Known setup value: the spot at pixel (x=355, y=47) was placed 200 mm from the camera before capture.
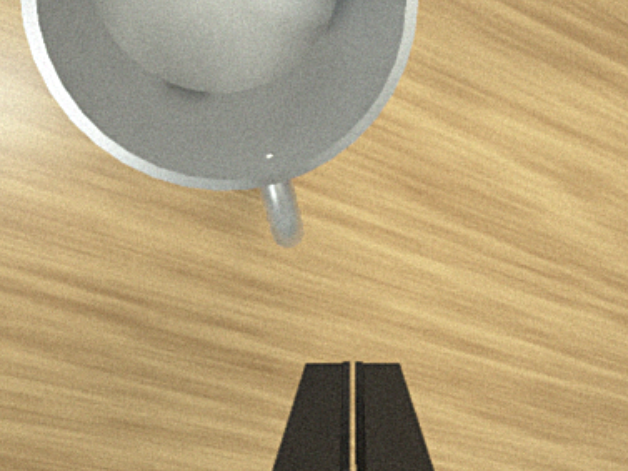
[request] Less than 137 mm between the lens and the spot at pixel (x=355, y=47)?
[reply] Nope
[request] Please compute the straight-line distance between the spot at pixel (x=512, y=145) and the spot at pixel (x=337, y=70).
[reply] About 108 mm
